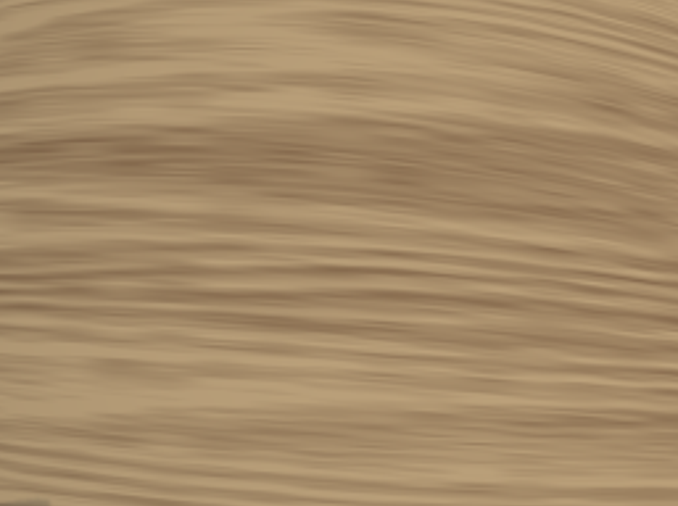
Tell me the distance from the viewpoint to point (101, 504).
9.3 in
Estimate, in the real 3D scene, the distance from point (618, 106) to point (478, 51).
2.5 in
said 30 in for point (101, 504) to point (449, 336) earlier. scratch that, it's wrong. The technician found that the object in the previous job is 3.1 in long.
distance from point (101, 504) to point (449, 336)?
6.5 in
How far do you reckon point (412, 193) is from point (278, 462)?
4.7 in
